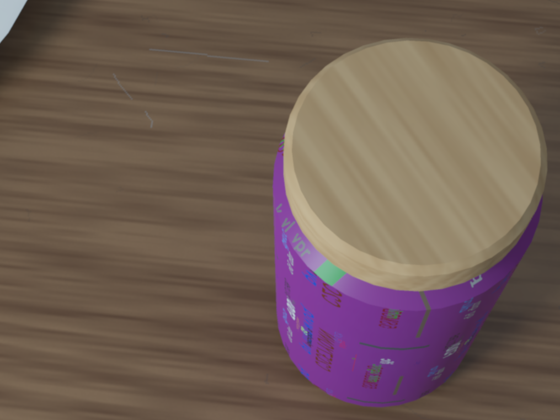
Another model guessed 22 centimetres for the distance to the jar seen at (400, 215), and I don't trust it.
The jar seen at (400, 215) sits 26 centimetres from the camera.
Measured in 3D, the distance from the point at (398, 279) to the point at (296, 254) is 3 centimetres.
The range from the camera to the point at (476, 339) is 39 centimetres.
